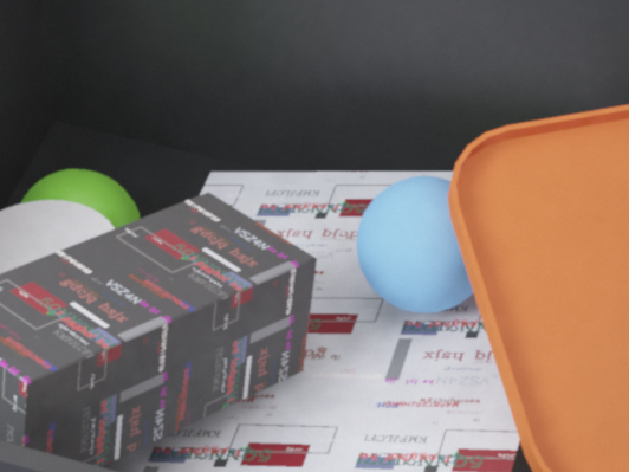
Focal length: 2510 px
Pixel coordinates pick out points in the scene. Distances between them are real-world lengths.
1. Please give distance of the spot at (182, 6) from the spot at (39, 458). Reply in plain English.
Straight-line distance, the spot at (182, 6) to the spot at (39, 458): 41 cm.
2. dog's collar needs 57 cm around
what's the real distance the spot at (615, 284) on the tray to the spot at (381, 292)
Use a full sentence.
The spot at (615, 284) on the tray and the spot at (381, 292) are 11 cm apart.
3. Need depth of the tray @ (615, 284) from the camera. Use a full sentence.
The range from the camera to the tray @ (615, 284) is 118 cm.
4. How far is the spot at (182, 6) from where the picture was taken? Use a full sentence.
The camera sees the spot at (182, 6) at a depth of 137 cm.
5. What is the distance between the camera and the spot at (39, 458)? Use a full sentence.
The depth at the spot at (39, 458) is 102 cm.
